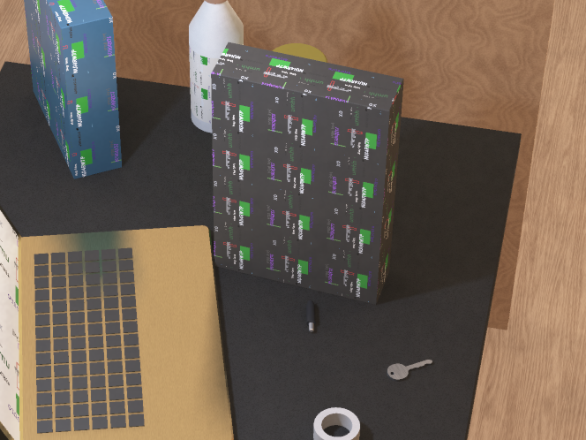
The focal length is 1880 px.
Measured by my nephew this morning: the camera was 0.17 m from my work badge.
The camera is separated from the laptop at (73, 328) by 2.04 m.
